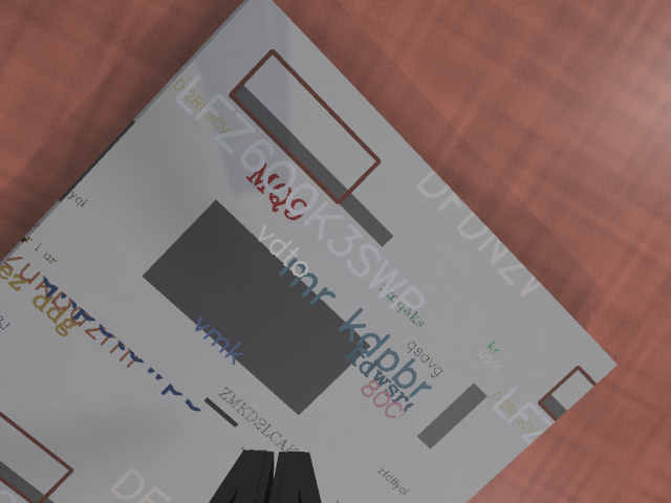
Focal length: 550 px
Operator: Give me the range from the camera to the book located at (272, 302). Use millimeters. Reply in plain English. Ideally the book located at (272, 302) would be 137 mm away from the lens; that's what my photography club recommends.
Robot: The book located at (272, 302) sits 138 millimetres from the camera.
